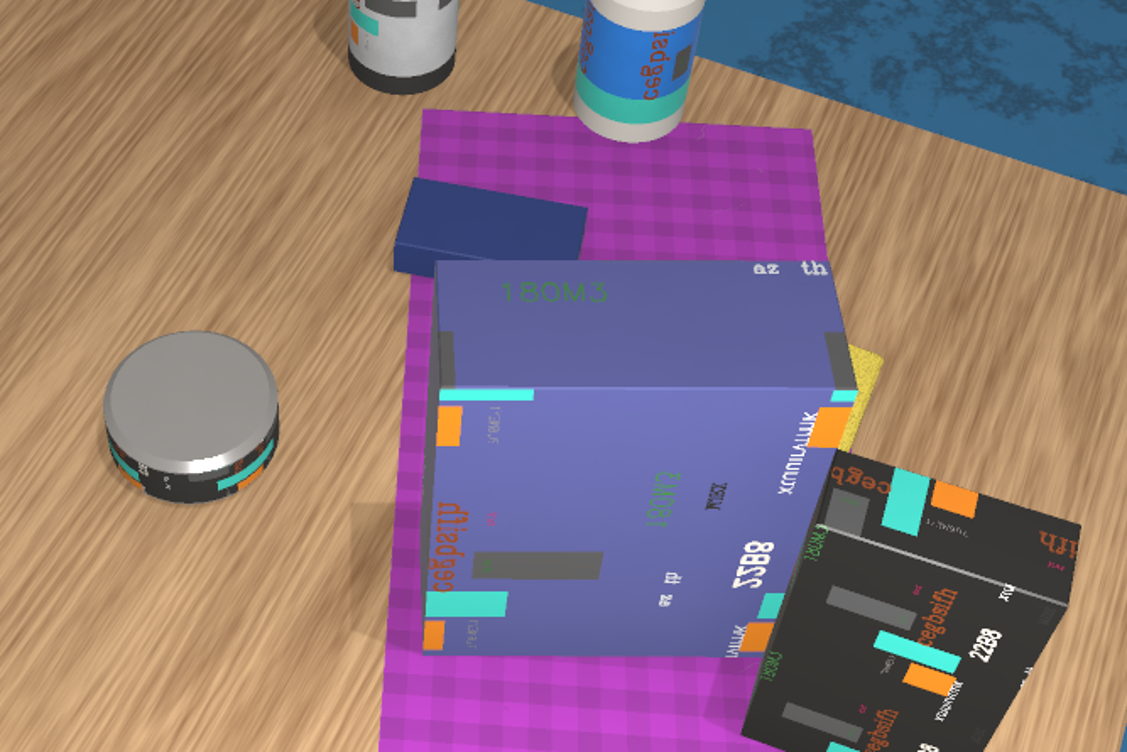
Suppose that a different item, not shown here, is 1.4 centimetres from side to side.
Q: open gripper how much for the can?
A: 8.3 centimetres.
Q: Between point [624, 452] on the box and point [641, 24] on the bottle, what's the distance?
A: 33.5 centimetres.
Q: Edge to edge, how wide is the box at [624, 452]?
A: 15.7 centimetres.
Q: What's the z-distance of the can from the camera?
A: 88.5 centimetres.
